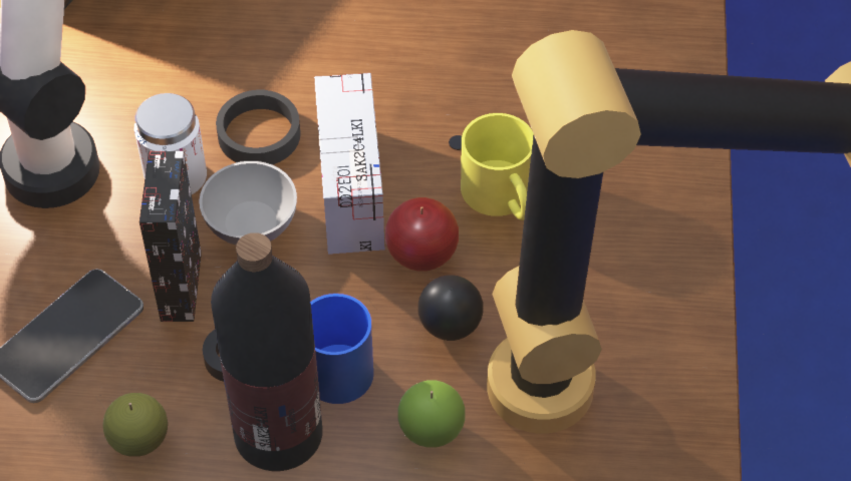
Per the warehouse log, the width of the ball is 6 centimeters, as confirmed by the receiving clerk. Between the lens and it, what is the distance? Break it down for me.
Real size ~ 6.0 cm, as given
Endpoints: (427, 285), (473, 330)
Size in the image = sqrt((473 - 427)**2 + (330 - 285)**2) = 64 px
Focal length ~ 1810 px
Depth = focal length * real size / size in the image = 1810 * 6.0 / 64 = 169.7 cm
